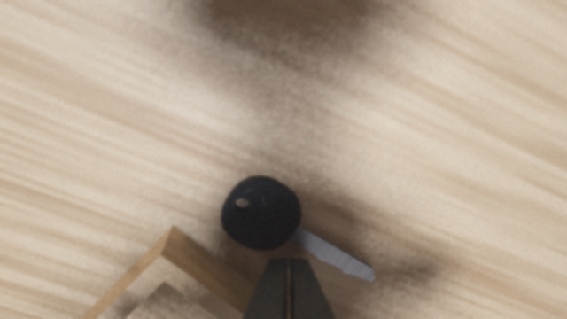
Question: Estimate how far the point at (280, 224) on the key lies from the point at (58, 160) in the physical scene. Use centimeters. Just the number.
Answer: 6.1

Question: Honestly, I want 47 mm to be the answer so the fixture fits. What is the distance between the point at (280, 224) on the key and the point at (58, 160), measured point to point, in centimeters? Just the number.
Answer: 6.1

